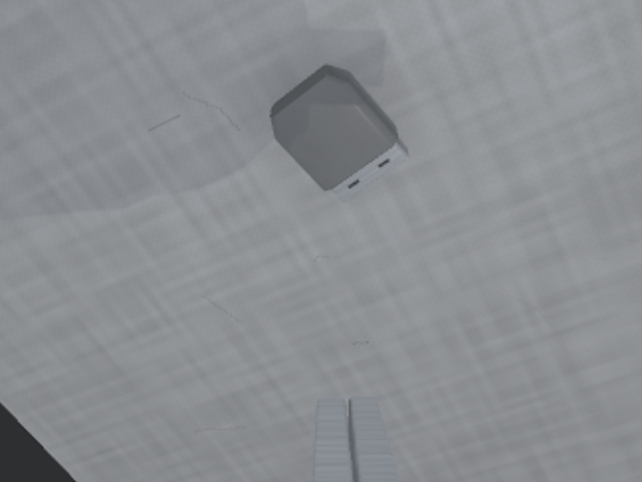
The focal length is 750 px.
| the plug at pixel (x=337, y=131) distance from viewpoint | 220 mm. |
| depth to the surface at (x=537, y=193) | 247 mm. |
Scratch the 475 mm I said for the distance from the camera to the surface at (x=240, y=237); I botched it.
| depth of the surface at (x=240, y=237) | 257 mm. |
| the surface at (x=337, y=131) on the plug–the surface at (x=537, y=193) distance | 72 mm. |
